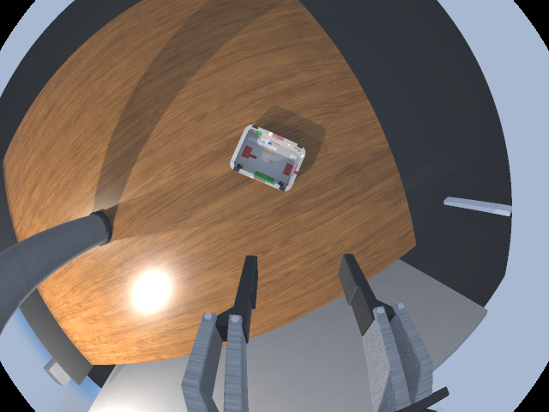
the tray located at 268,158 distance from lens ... 15.6 inches.
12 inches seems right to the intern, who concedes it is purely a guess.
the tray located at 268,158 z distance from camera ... 15.6 inches.
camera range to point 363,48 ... 49.4 inches.
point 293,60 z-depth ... 14.7 inches.
